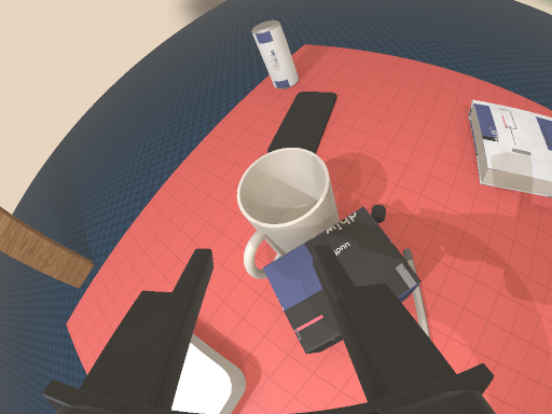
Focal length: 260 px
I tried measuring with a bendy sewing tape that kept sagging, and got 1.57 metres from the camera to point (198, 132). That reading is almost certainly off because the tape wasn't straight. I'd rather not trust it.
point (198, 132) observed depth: 1.654 metres
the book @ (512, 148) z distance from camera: 0.233 metres
